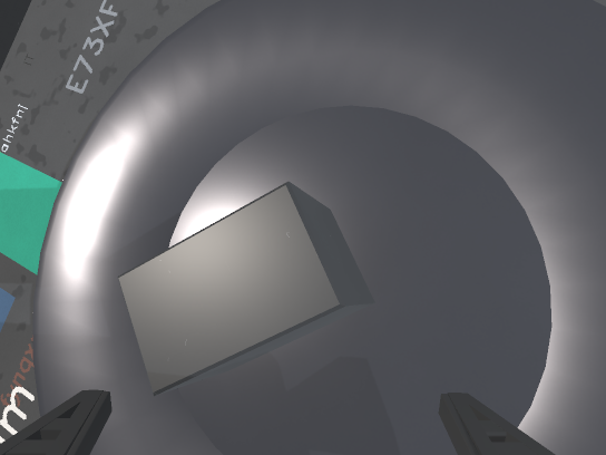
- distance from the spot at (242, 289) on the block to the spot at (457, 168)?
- ~7.7 cm
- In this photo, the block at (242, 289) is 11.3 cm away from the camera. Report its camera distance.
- 11.3 cm
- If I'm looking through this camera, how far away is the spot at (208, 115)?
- ~16.9 cm
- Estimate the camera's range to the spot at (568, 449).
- ~12.2 cm
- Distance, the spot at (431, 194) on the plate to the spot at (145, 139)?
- ~10.8 cm
